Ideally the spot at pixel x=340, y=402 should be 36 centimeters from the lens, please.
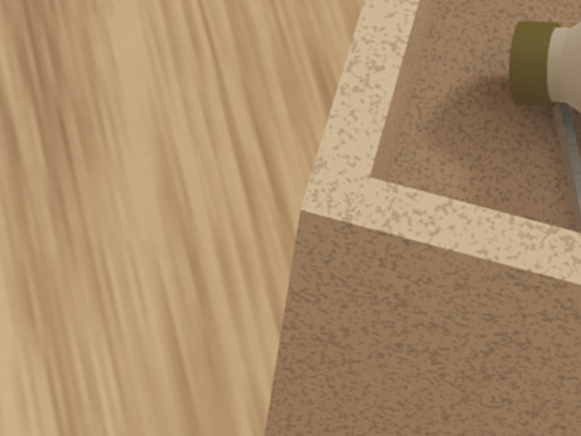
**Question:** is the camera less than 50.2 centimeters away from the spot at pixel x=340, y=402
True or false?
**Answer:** true

